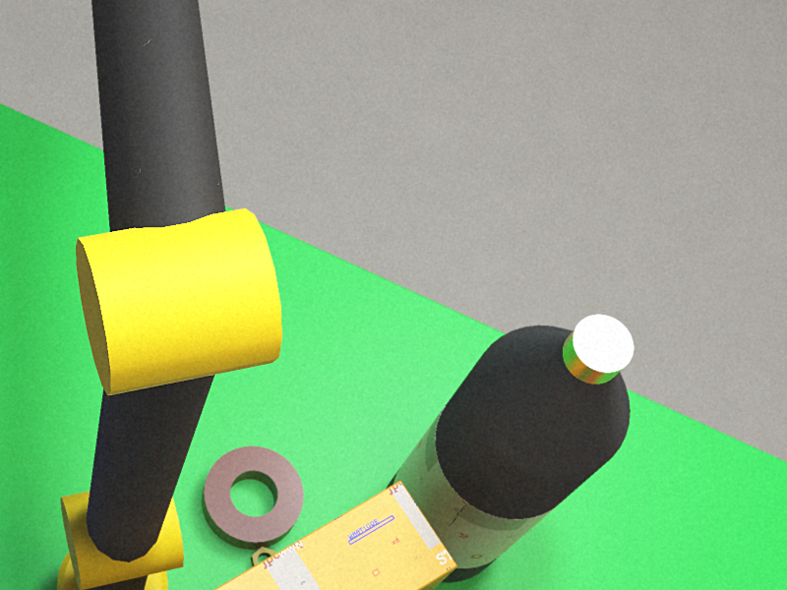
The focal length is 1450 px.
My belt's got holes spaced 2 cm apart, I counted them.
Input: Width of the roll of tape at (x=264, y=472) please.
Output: Approx. 6.6 cm.
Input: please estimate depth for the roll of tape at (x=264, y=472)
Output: Approx. 96.6 cm.
